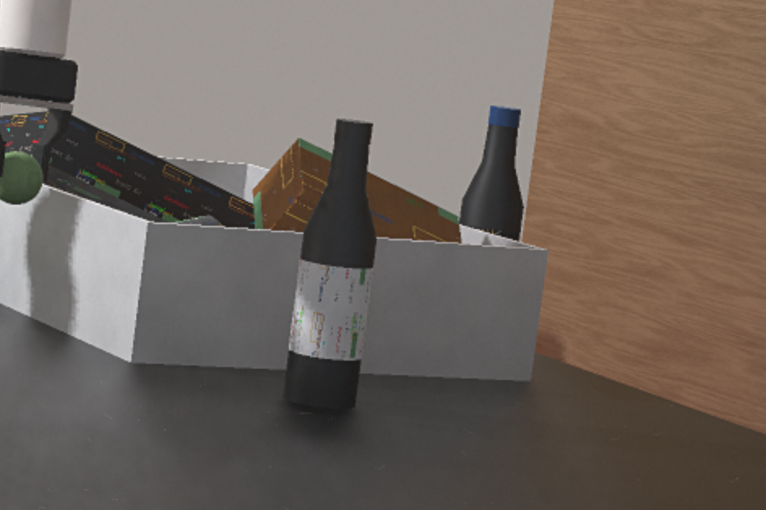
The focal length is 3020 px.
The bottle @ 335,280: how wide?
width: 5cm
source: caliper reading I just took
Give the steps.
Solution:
True size = 5.0 cm (from the question)
So the width is 5.0 cm.
